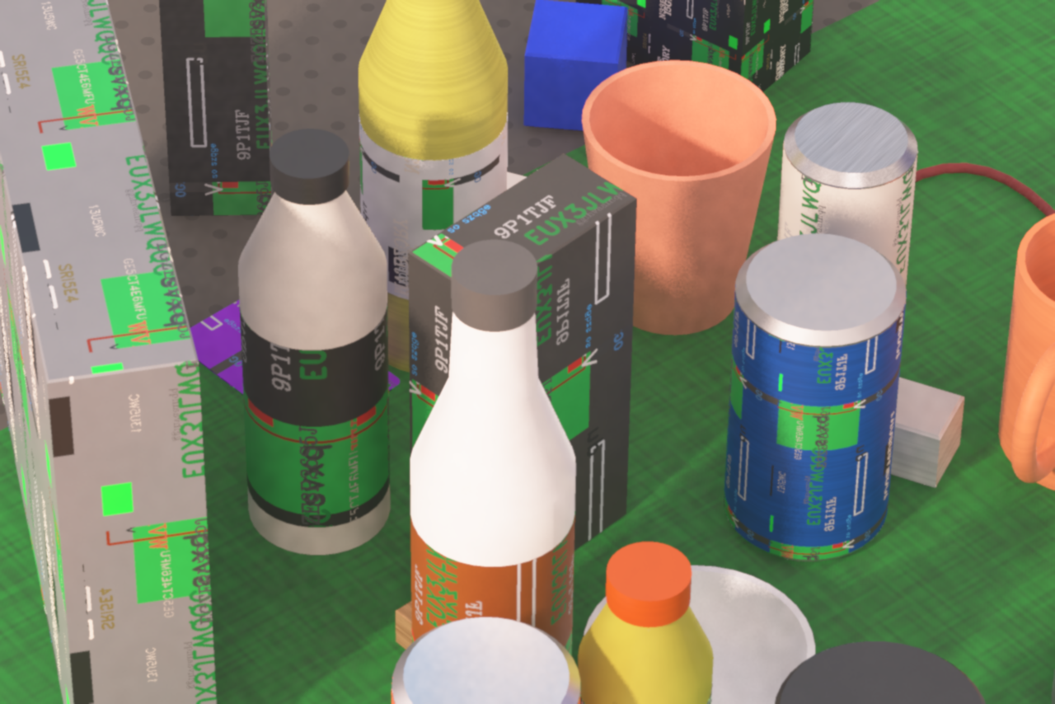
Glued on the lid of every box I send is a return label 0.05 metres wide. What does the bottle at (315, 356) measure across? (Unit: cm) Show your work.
Depth ~ 170.6 cm
Edge pixels: (240, 343), (387, 340)
Size in the image = sqrt((387 - 240)**2 + (343 - 340)**2) = 147 px
Focal length ~ 4410 px
Real size = depth * size in the image / focal length = 170.6 * 147 / 4410 = 5.7 cm
